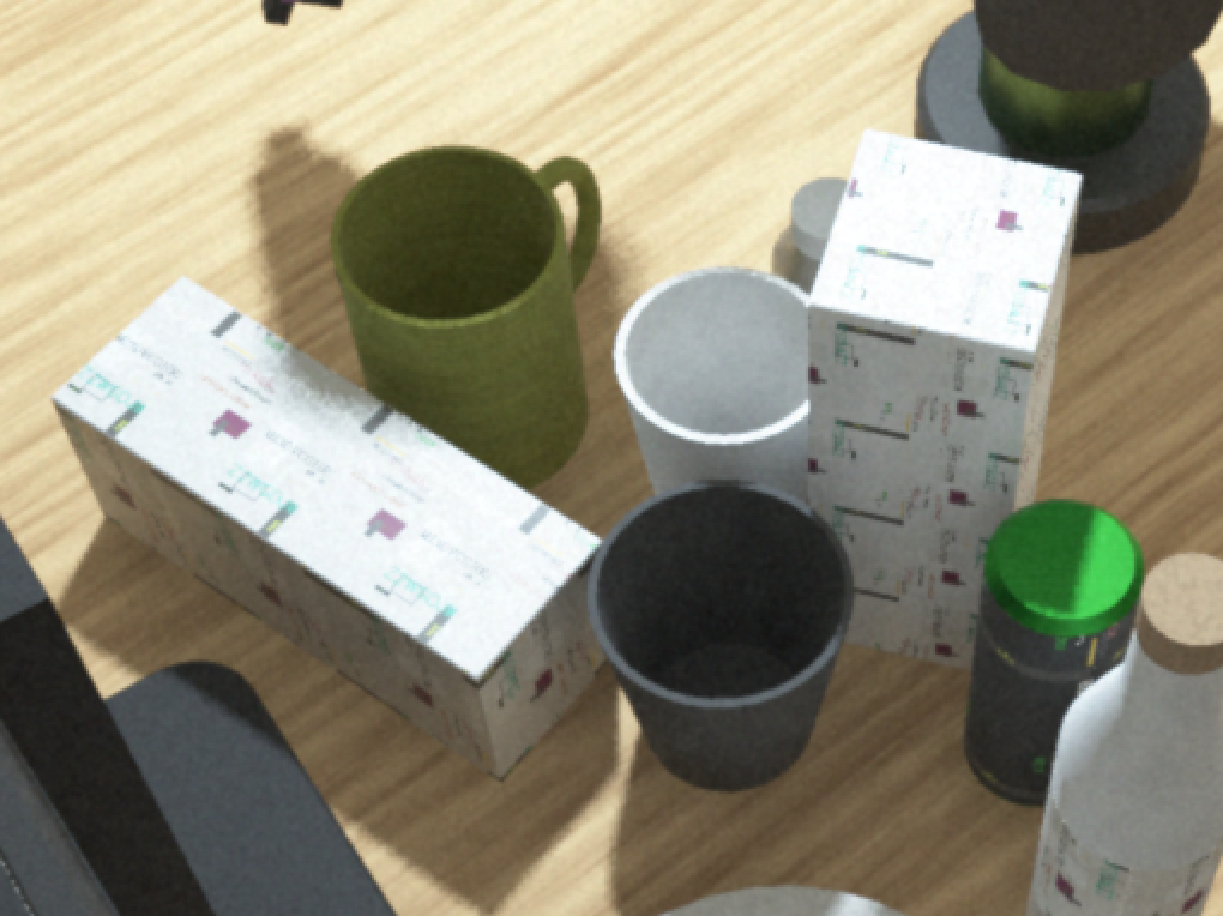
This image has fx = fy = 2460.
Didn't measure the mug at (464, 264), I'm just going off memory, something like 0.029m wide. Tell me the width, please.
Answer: approximately 0.084m
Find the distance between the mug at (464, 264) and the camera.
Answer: approximately 0.964m
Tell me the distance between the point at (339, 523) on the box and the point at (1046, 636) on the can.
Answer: approximately 0.257m
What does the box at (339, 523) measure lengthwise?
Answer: approximately 0.213m
